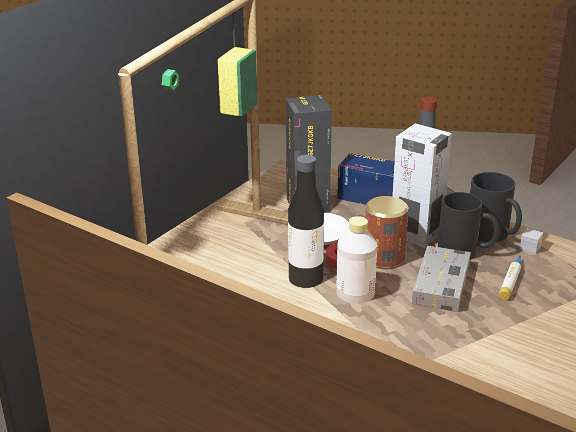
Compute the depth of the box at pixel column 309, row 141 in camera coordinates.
1.65 m
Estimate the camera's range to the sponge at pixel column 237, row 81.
1.45 m
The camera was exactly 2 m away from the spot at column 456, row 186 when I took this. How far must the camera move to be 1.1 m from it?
0.9 m
